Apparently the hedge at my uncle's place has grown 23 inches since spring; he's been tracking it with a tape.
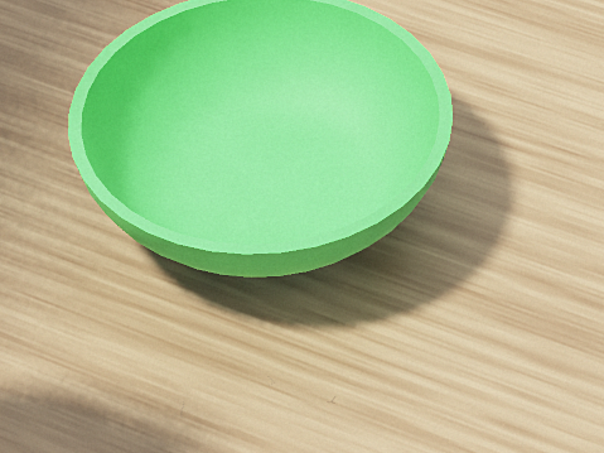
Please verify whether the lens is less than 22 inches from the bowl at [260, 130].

No

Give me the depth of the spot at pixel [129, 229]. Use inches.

It's 26 inches away.

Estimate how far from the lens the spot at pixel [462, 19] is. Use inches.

The camera is 29 inches from the spot at pixel [462, 19].

